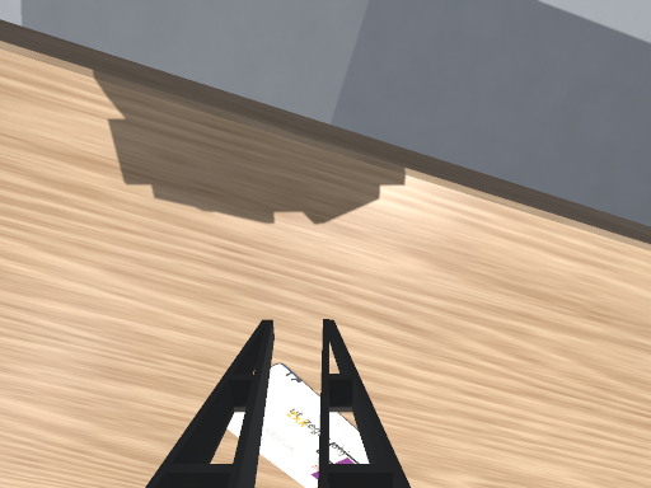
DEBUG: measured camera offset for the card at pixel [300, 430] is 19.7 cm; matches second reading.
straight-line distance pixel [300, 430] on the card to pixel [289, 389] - 2.6 cm
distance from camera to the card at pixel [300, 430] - 19.7 cm
